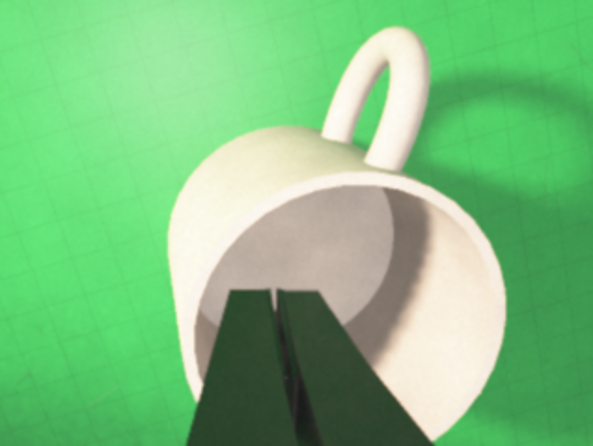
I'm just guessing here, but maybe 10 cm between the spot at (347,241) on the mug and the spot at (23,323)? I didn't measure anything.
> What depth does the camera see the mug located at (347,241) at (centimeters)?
26 cm
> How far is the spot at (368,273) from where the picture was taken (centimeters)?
26 cm
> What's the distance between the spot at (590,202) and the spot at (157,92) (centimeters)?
17 cm
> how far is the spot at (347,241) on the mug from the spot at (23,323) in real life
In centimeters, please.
12 cm
